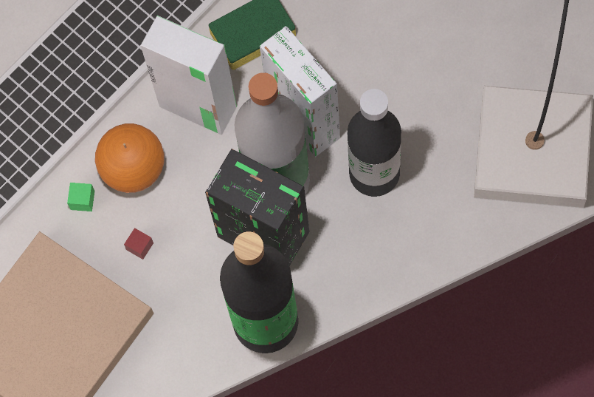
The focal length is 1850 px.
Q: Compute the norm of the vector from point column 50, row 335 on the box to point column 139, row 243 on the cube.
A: 15 centimeters
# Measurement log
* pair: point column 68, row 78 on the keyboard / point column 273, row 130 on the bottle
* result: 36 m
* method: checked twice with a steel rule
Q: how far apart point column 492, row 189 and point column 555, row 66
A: 19 centimeters
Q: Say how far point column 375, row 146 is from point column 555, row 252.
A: 83 centimeters
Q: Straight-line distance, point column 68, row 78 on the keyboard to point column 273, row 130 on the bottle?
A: I think there's been a mix-up: it looks like 36 centimeters, not 36 m.
